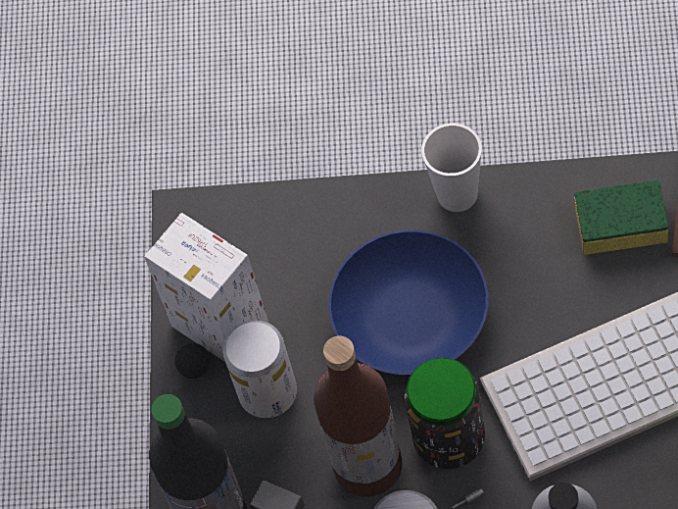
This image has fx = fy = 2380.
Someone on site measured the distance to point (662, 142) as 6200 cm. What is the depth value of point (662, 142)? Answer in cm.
I think there's been a mix-up: it looks like 350 cm, not 6200 cm.
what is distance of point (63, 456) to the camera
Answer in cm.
337 cm
